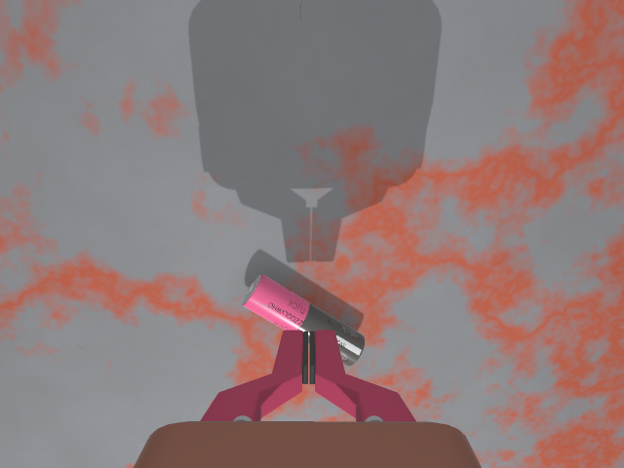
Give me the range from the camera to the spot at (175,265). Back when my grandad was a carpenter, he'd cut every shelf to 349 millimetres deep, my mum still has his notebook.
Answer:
165 millimetres
